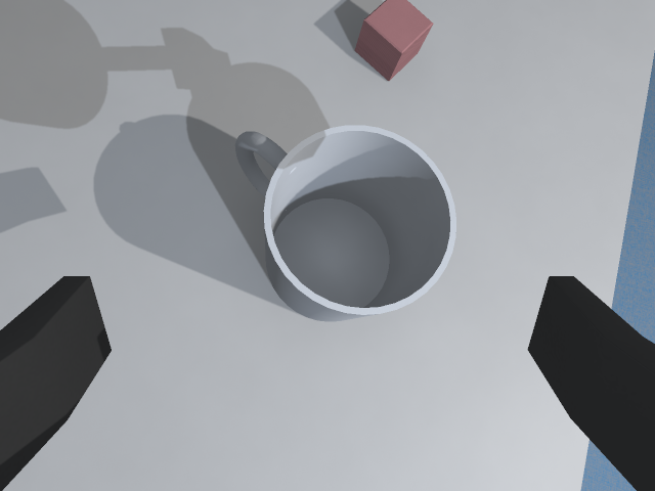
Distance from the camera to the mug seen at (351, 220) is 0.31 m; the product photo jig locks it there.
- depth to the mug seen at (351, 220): 0.31 m
